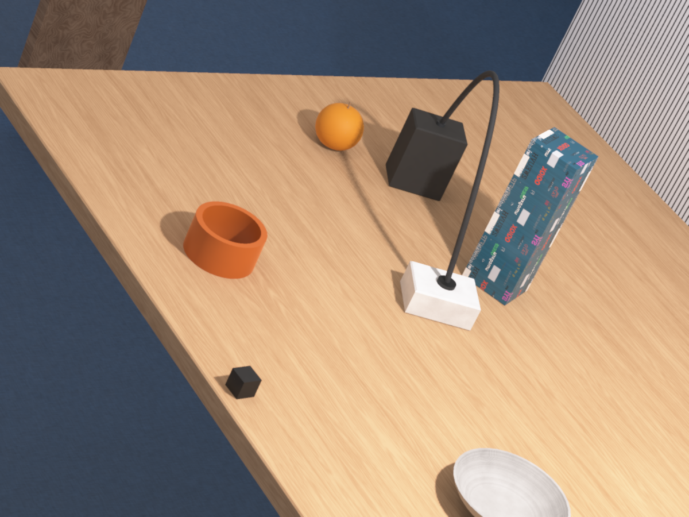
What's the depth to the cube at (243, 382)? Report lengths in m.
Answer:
2.22
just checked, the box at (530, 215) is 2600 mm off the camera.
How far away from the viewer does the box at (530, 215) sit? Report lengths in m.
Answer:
2.6
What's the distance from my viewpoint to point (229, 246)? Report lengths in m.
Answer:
2.43
